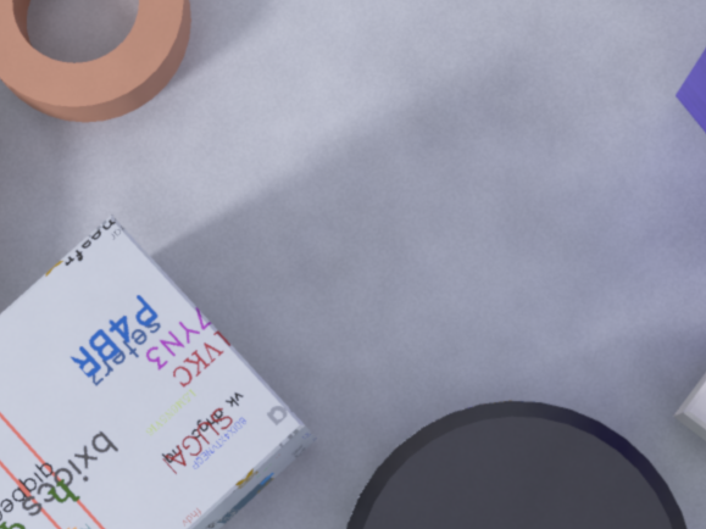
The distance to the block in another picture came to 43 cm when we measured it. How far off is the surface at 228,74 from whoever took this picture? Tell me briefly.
The distance from the camera to the surface at 228,74 is 51.3 cm.
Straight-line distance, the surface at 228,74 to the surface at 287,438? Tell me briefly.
The Euclidean distance from the surface at 228,74 to the surface at 287,438 measures 12 cm.
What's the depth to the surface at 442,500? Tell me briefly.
The range from the camera to the surface at 442,500 is 46.2 cm.
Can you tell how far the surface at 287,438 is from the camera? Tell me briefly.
The distance between the lens and the surface at 287,438 is 43.3 cm.
